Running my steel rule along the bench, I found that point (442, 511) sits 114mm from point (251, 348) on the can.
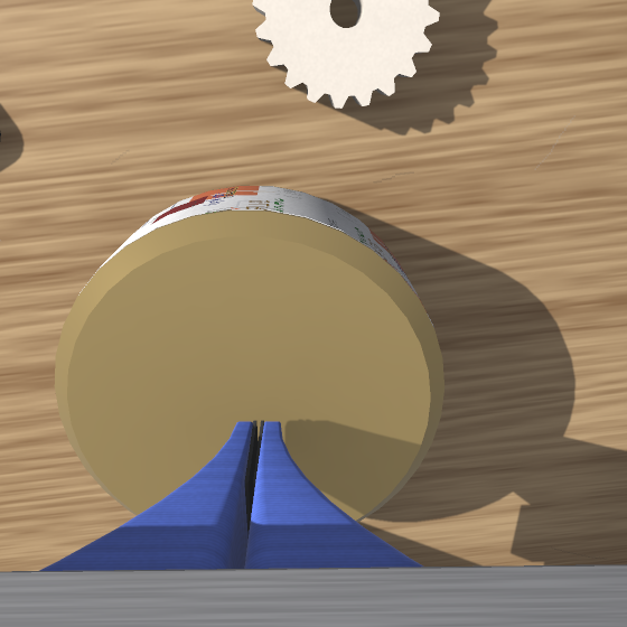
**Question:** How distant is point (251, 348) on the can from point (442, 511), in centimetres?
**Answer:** 11.4 cm

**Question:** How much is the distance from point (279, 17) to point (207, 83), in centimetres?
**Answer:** 2.7 cm

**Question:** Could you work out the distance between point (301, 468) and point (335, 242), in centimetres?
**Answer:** 6 cm

